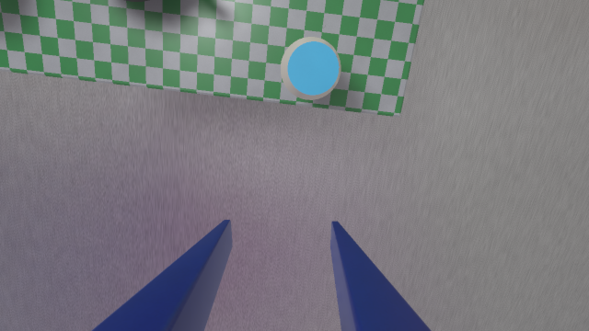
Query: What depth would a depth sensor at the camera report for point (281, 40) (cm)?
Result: That's 28.8cm.
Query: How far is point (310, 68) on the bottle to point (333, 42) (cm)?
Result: Straight line: 12.2cm.
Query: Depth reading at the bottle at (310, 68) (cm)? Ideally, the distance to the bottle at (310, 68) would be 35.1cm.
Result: Approximately 18.3cm.
